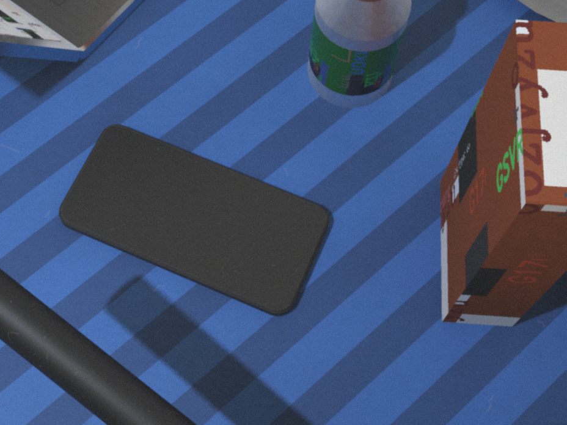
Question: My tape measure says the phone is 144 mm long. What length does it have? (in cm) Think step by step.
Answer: True size ≈ 14.4 cm (given)
There's nothing to calculate: the length is 14.4 cm.
